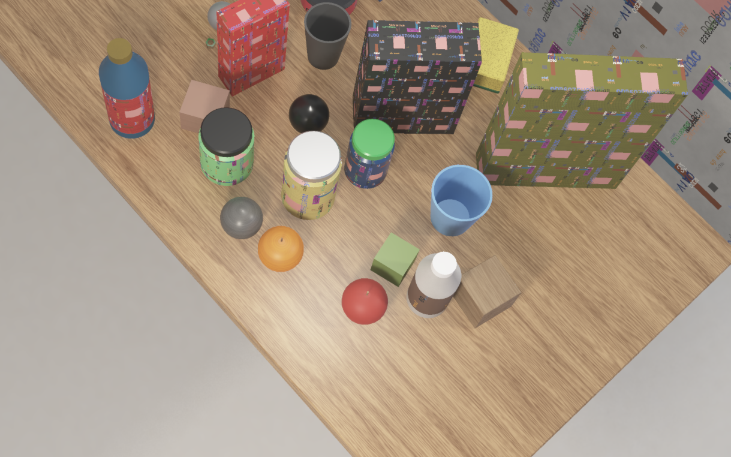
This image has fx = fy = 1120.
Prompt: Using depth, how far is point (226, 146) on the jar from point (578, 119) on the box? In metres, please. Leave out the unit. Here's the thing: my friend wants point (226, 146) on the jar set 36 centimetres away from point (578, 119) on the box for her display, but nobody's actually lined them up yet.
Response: 0.45

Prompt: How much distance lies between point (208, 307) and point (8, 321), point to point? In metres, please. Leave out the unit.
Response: 0.37

